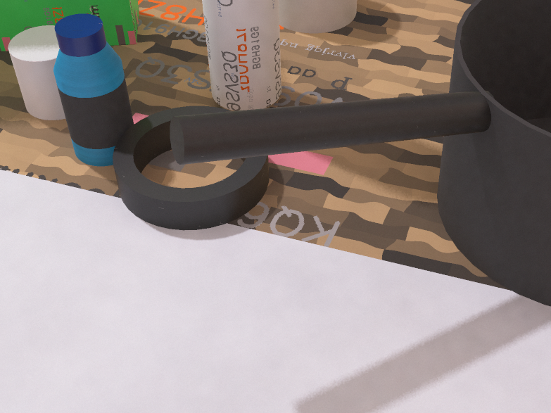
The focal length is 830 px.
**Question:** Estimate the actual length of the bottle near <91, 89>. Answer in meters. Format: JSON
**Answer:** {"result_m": 0.101}

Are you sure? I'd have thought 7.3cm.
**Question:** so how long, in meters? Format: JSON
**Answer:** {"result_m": 0.101}

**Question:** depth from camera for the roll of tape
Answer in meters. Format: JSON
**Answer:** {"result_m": 0.515}

